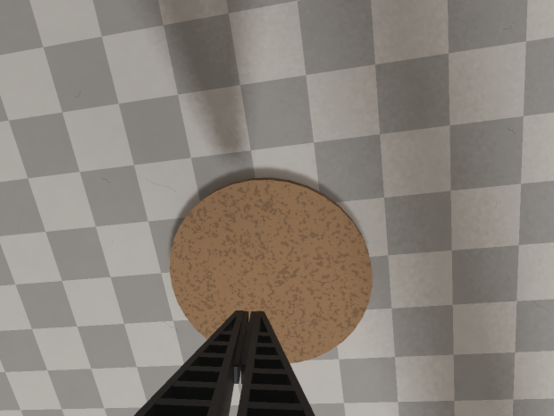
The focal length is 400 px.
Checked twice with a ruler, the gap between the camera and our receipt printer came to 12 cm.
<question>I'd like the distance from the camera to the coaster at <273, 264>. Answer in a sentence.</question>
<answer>The coaster at <273, 264> has a depth from the camera of 17.5 cm.</answer>
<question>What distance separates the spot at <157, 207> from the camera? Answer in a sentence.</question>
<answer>The range from the camera to the spot at <157, 207> is 17.7 cm.</answer>
